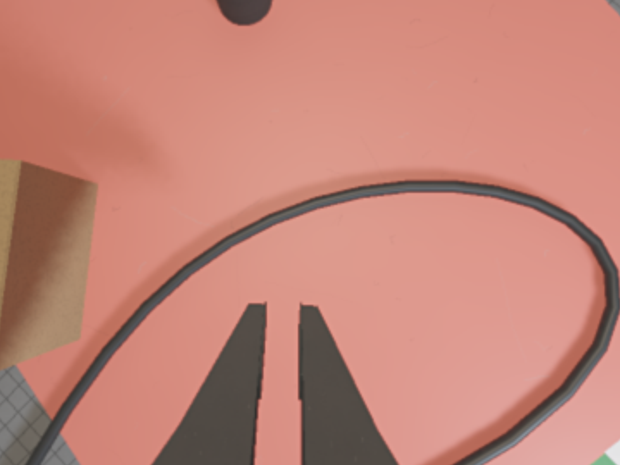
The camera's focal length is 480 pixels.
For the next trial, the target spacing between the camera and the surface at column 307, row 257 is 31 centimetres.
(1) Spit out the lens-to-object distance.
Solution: 21 centimetres
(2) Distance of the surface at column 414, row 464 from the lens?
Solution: 20.7 centimetres
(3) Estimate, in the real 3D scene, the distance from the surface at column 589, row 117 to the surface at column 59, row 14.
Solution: 24.5 centimetres
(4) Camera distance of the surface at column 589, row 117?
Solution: 21.2 centimetres
